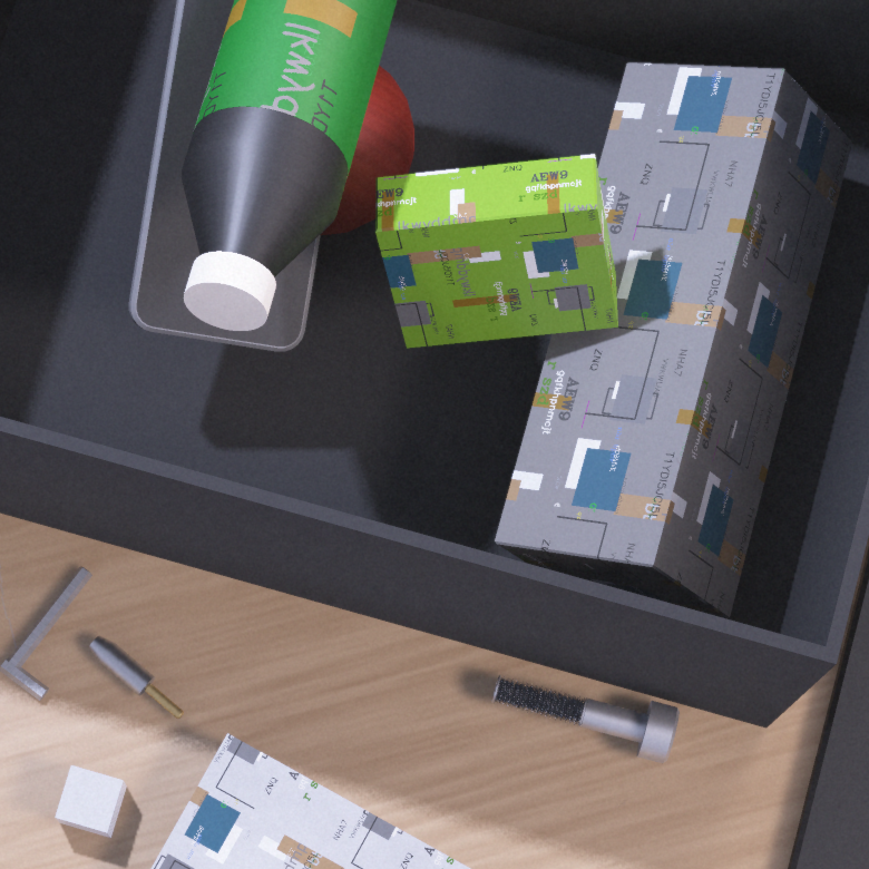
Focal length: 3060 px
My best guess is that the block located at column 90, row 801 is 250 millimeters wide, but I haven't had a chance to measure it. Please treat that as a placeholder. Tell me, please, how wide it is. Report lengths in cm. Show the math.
Distance from the camera ≈ 118.1 cm
Edges: (62, 792), (118, 809)
Span in pixels = √((118 − 62)² + (809 − 792)²) = 59 px
Actual span = distance from the camera × span in pixels ÷ focal length = 118.1 × 59 ÷ 3060 = 2.3 cm
